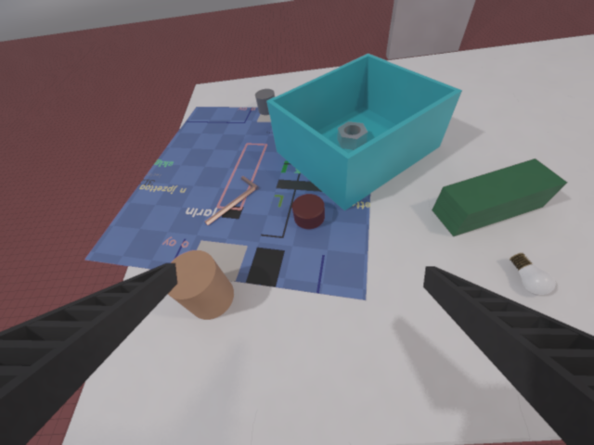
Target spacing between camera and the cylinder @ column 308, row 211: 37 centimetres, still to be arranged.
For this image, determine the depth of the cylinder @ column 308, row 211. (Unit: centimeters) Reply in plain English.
The camera sees the cylinder @ column 308, row 211 at a depth of 31 centimetres.

